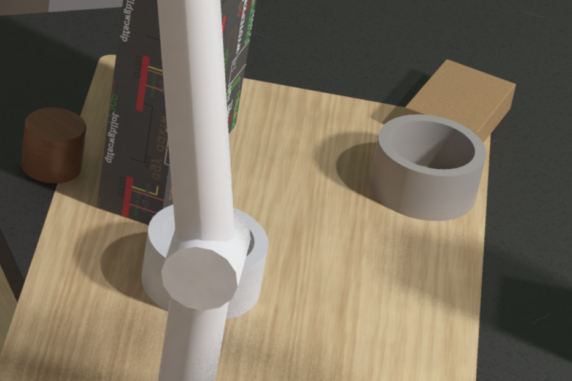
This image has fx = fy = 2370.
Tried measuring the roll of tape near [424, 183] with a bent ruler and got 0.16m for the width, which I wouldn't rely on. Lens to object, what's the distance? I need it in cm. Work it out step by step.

Real size ≈ 9.4 cm
Edges: (374, 155), (480, 180)
Size in the image = √((480 − 374)² + (180 − 155)²) = 109 px
Distance from the camera = focal length × real size ÷ size in the image = 2370 × 9.4 ÷ 109 = 204.4 cm
